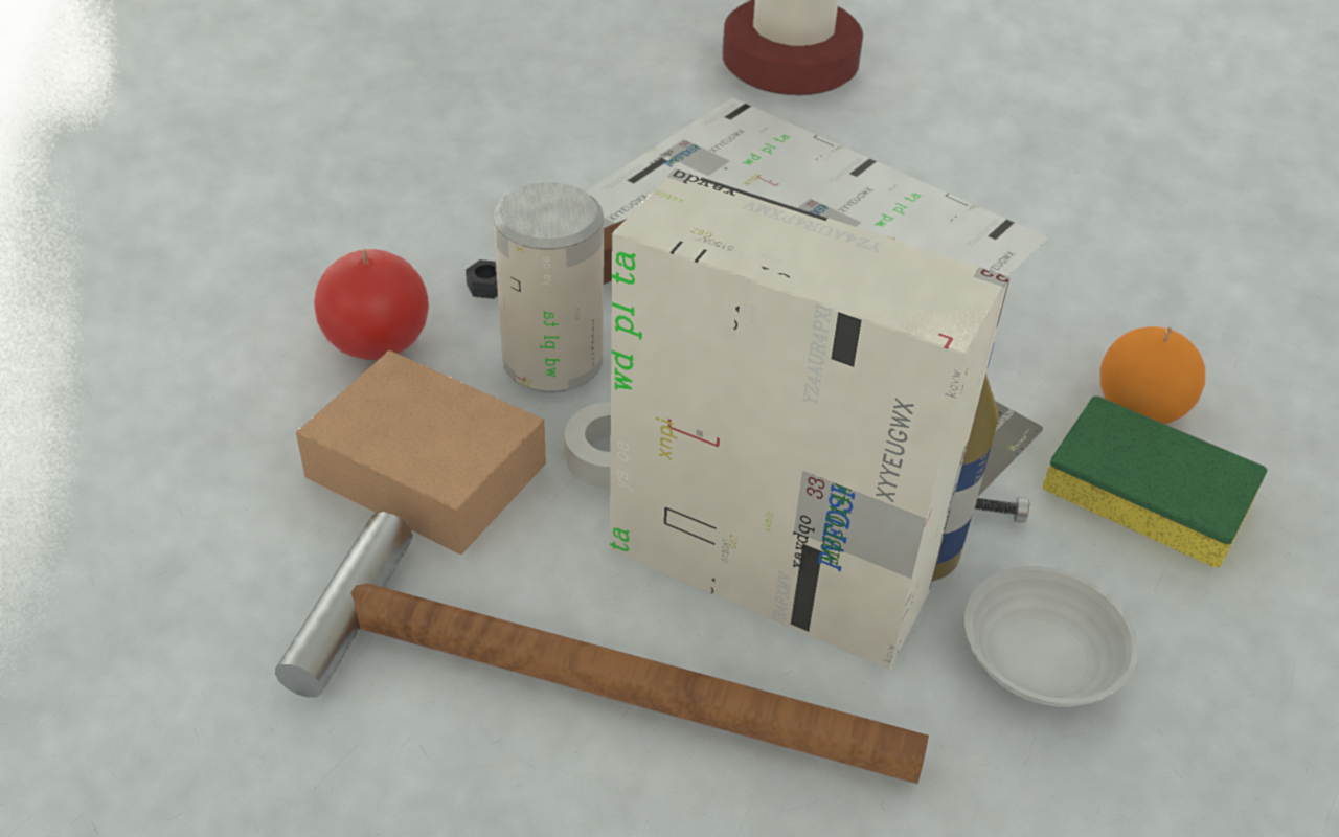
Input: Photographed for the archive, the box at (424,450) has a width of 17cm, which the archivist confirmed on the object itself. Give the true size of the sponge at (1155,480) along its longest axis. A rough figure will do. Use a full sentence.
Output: The overall length of the sponge at (1155,480) works out to 15cm.
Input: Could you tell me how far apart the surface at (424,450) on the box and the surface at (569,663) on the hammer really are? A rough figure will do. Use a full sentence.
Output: Measured point to point, the surface at (424,450) on the box and the surface at (569,663) on the hammer are 23cm apart.
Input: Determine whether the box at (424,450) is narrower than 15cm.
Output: nope
